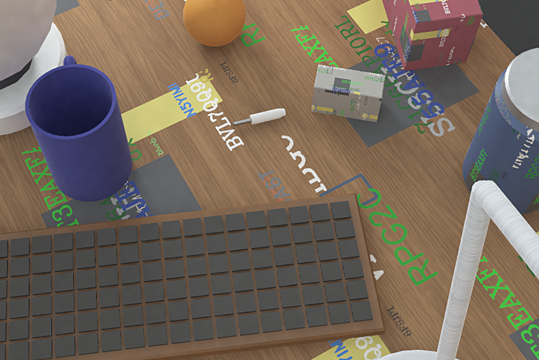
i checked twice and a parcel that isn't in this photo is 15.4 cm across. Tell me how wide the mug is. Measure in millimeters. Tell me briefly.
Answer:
I'd put it at 73 millimetres.
